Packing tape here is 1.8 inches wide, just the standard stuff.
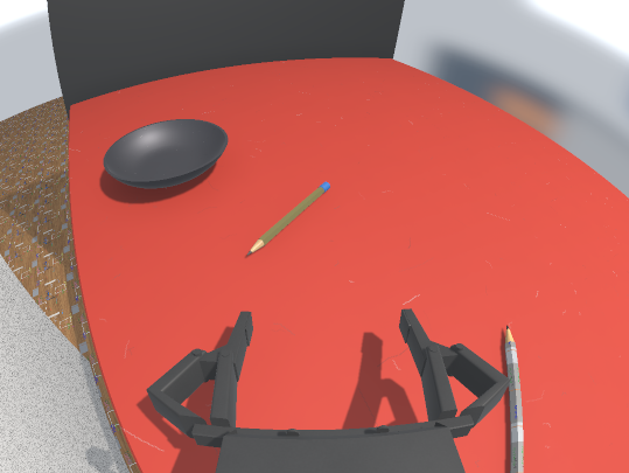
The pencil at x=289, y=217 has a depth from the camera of 10.9 inches.
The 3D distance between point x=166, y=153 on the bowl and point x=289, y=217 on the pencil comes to 7.4 inches.
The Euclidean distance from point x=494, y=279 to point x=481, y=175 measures 7.9 inches.
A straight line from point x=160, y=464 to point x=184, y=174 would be 9.2 inches long.
